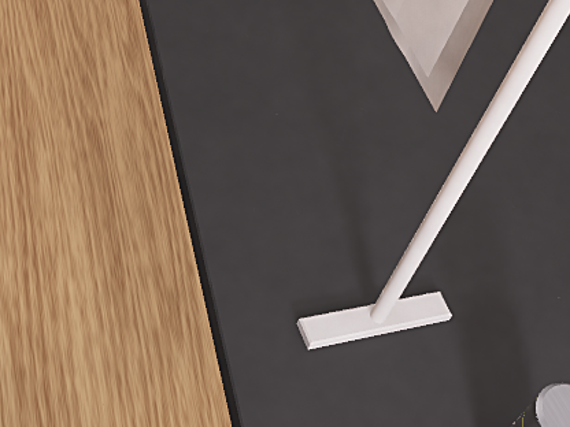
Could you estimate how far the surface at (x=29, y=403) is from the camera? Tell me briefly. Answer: Close to 196.3 centimetres.
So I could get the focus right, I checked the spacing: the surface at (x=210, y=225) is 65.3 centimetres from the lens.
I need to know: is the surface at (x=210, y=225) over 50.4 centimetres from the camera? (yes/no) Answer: Yes
